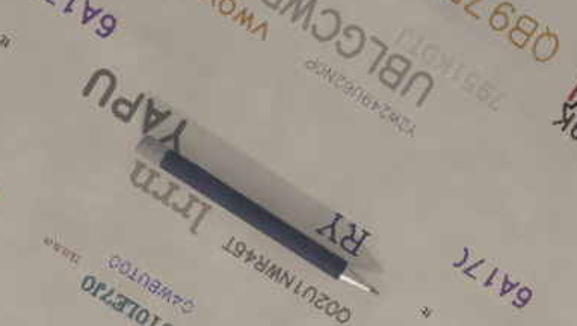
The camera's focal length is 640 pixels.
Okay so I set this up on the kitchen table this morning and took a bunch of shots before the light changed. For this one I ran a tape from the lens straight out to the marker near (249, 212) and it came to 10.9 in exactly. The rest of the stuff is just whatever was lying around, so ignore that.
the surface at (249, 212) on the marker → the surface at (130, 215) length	2.2 in
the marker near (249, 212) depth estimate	10.9 in
